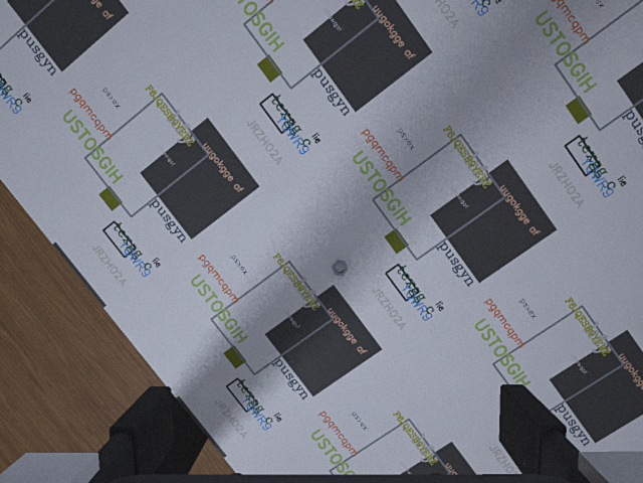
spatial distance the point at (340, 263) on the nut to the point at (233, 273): 10 centimeters
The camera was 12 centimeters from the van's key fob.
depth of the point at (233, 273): 39.6 centimeters
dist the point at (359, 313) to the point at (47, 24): 38.1 centimeters
